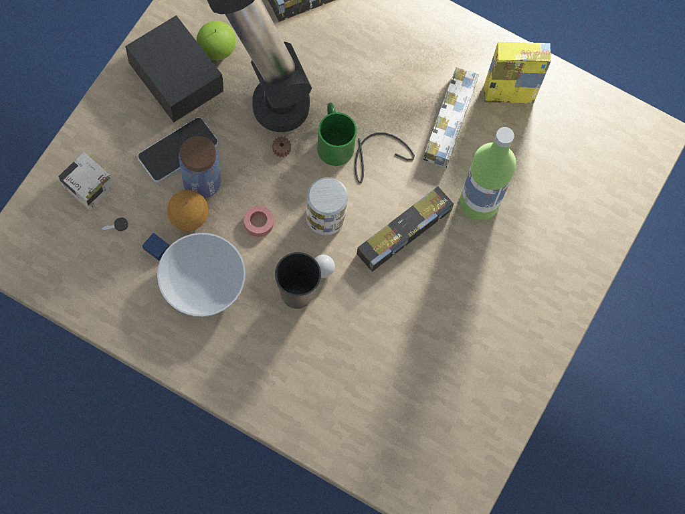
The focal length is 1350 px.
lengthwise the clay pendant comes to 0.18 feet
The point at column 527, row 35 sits 11.6 feet from the camera.
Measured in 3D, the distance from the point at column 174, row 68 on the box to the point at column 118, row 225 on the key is 1 foot.
